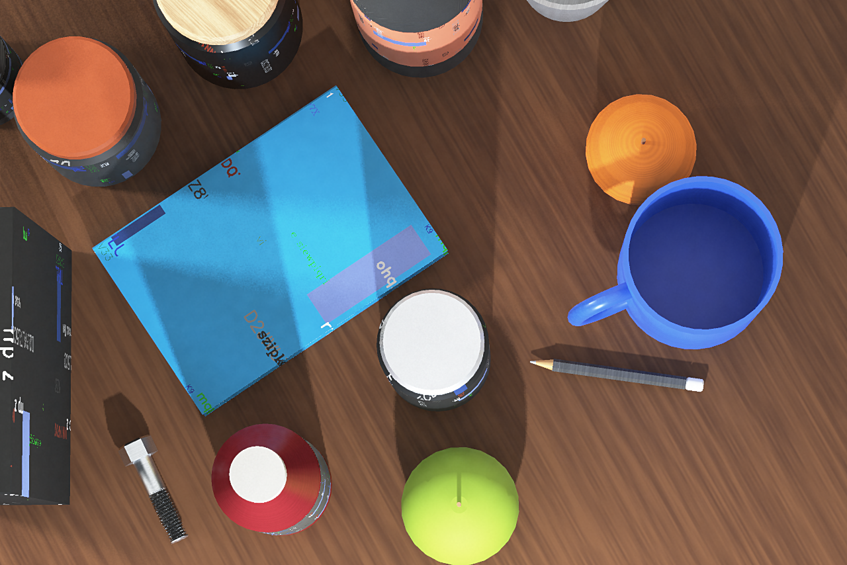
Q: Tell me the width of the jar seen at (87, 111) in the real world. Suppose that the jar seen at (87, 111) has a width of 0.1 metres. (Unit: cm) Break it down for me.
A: Actual size ≈ 10.0 cm (given)
There's nothing to calculate: the width is 10.0 cm.
